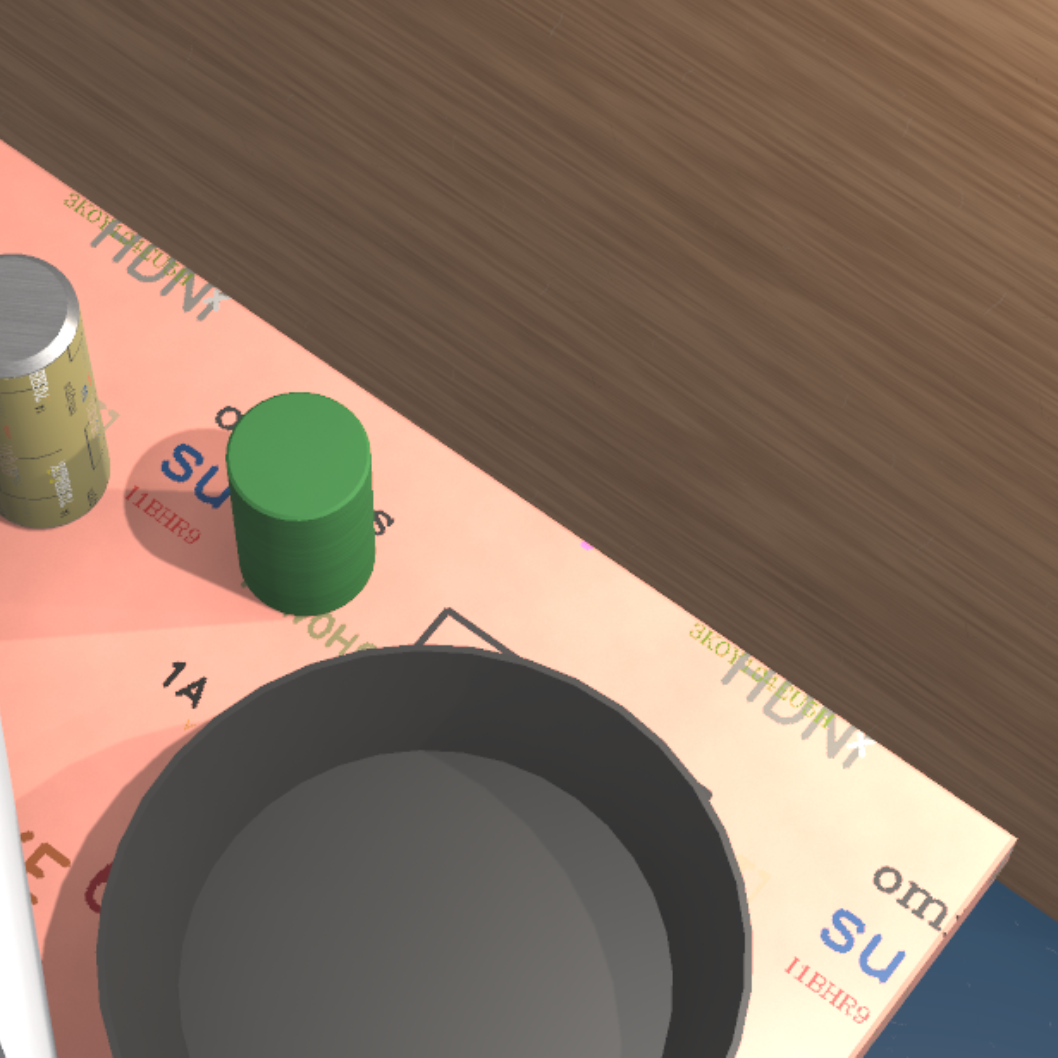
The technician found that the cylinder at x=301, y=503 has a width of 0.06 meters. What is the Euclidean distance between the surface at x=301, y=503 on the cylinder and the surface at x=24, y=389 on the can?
about 0.13 meters
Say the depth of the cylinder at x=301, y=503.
about 1.41 meters
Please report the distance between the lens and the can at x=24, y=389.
about 1.39 meters
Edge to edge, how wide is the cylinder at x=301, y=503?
0.06 meters
